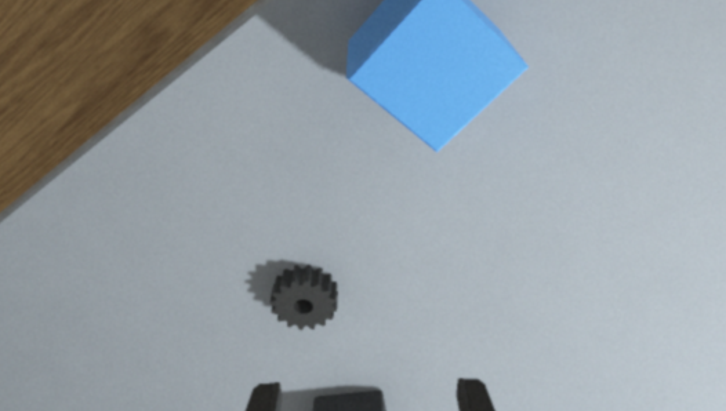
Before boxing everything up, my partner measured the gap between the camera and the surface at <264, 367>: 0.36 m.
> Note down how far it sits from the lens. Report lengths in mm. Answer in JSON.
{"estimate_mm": 360}
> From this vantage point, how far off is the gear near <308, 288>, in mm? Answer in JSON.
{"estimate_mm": 300}
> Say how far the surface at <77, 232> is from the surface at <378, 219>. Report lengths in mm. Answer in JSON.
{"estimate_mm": 165}
